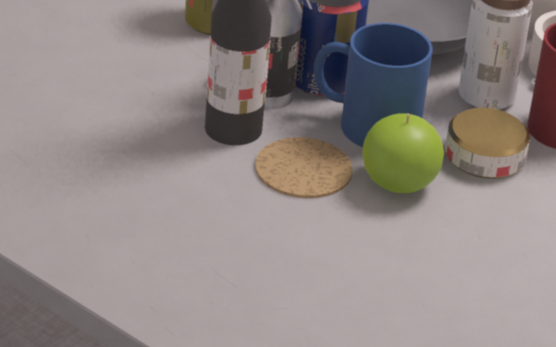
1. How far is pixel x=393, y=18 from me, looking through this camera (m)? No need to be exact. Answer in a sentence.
That's 2.1 meters.
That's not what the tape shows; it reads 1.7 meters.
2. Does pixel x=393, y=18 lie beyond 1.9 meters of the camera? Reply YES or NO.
NO
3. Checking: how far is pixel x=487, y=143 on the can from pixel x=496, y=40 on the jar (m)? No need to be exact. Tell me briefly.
0.1 meters
